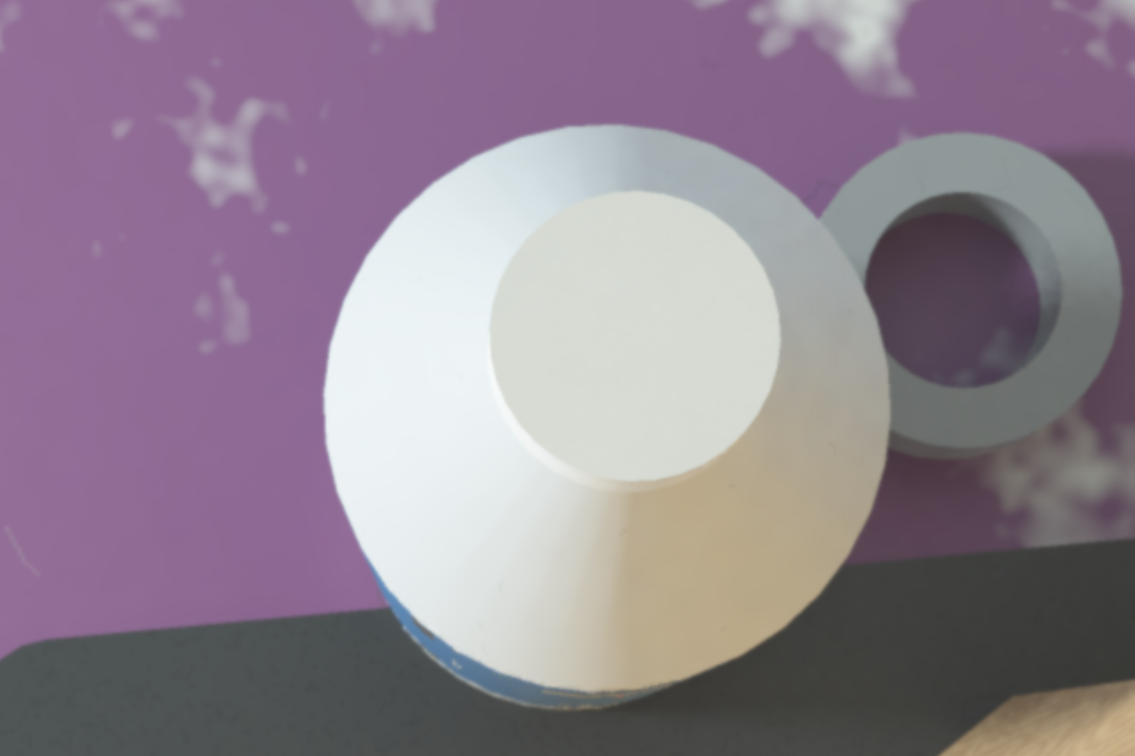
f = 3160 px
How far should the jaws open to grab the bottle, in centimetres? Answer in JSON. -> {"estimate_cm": 6.8}
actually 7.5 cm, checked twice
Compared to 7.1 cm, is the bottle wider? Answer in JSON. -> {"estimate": true}
